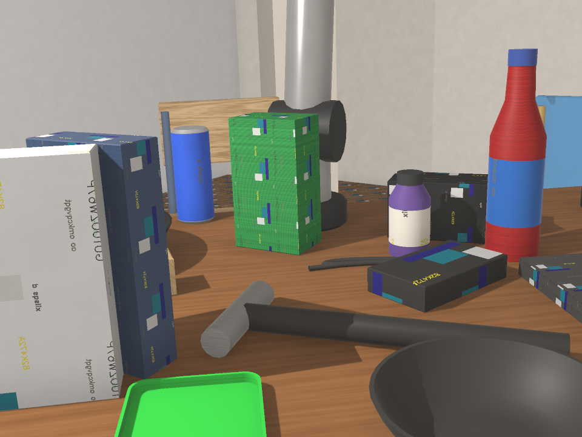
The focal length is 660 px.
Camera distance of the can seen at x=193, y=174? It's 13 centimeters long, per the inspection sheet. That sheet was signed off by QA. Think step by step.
Actual size ≈ 13.0 cm, as given
Opposite edges: (189, 126), (195, 223)
Size in pixels = √((195 - 189)² + (223 - 126)²) = 97 px
Depth = focal length × actual size / size in pixels = 660 × 13.0 / 97 = 88.5 cm
